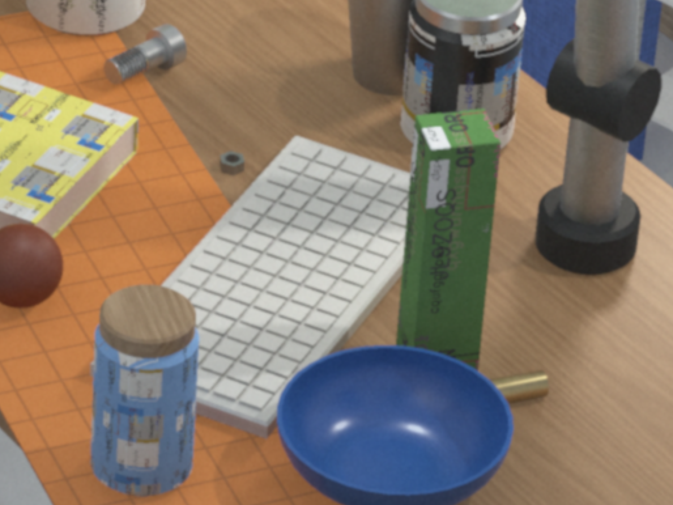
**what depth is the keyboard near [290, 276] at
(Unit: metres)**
2.91 meters

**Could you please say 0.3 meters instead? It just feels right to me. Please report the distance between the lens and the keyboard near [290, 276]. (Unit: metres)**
2.91 meters

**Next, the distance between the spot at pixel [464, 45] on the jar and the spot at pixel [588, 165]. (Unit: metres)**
0.14 meters

